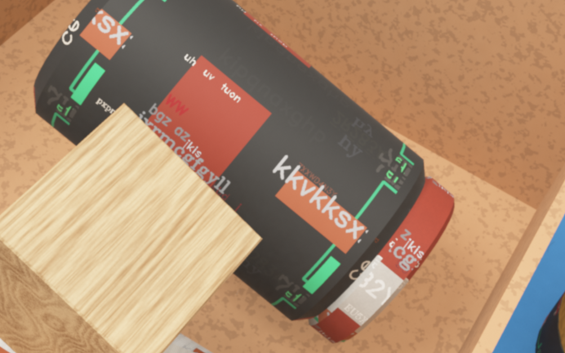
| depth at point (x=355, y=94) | 0.525 metres. |
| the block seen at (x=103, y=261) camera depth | 0.314 metres. |
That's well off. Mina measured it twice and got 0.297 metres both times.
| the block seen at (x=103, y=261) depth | 0.297 metres. |
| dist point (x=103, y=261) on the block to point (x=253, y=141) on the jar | 0.087 metres. |
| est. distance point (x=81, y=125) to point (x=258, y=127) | 0.061 metres. |
